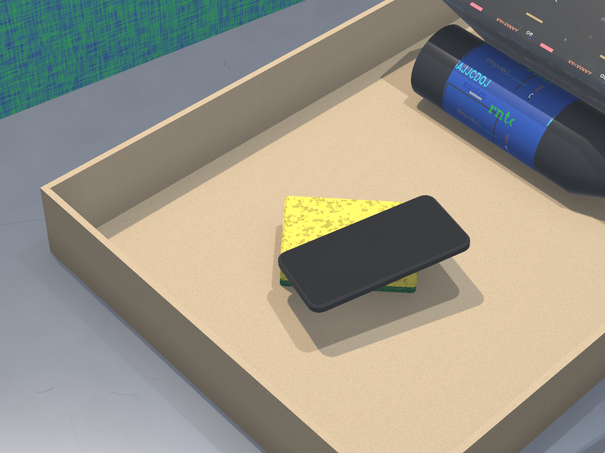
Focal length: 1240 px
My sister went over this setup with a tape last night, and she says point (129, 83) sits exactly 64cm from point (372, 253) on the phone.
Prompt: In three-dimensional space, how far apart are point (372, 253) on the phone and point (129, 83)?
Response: 64cm.

